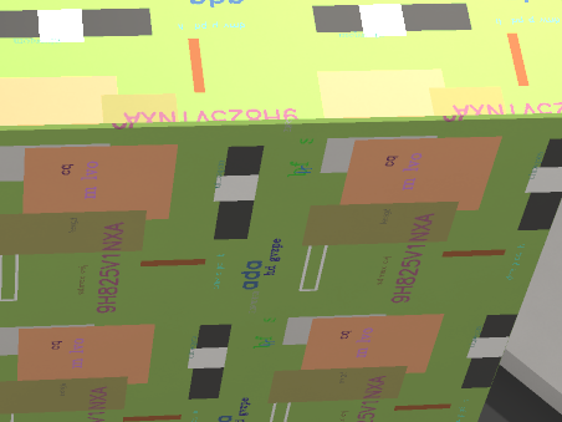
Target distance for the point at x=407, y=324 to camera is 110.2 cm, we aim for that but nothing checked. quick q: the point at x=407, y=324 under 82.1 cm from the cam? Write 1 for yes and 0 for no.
1
